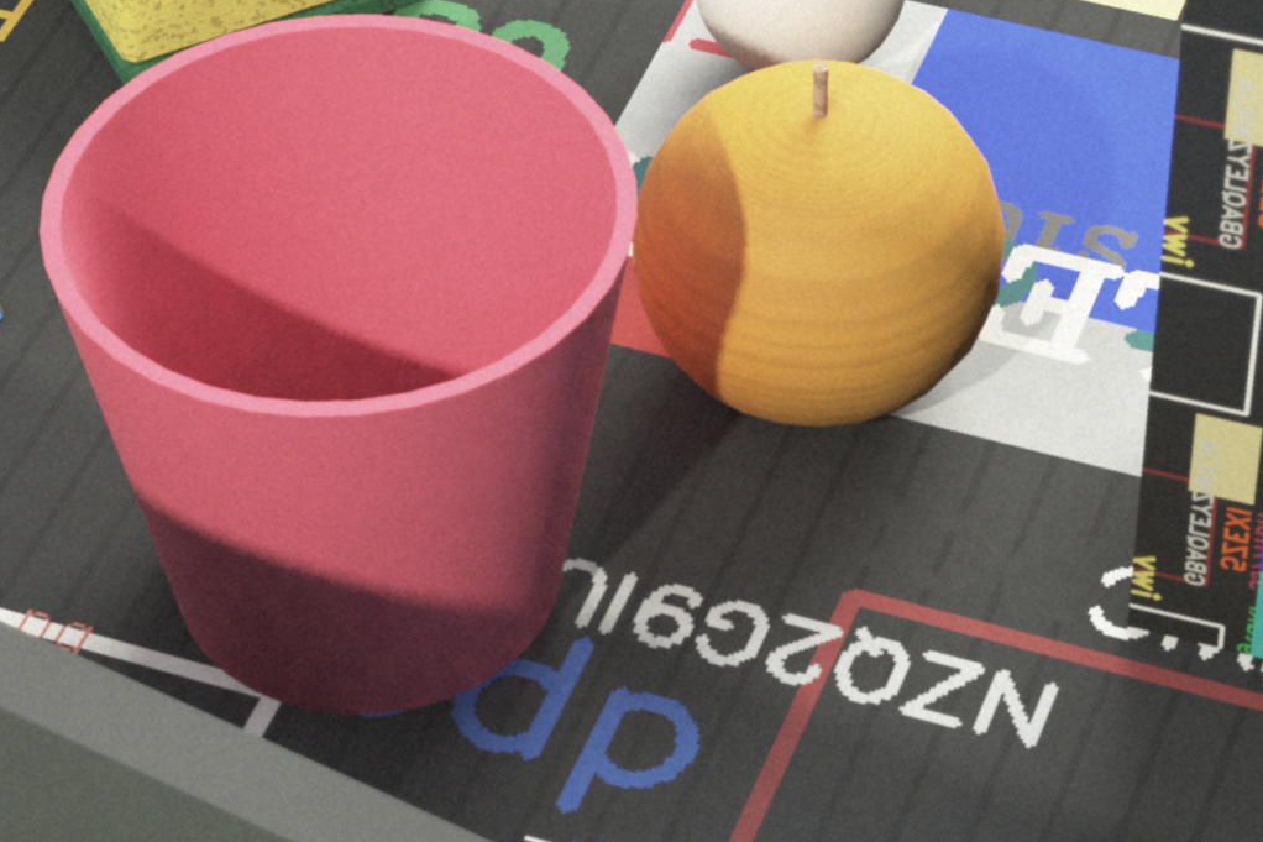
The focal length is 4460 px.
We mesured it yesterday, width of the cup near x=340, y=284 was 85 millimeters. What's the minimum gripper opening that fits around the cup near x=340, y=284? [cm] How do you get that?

Actual size = 8.5 cm (from the question)
So the width is 8.5 cm.
